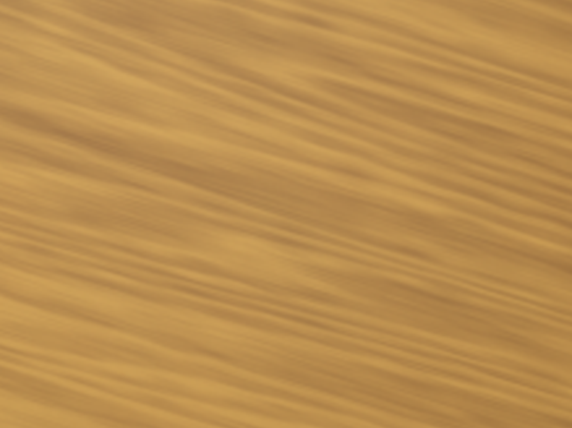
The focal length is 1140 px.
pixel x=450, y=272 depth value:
25 centimeters.
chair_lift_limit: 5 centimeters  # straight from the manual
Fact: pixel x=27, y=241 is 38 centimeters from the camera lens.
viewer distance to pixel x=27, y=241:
38 centimeters.
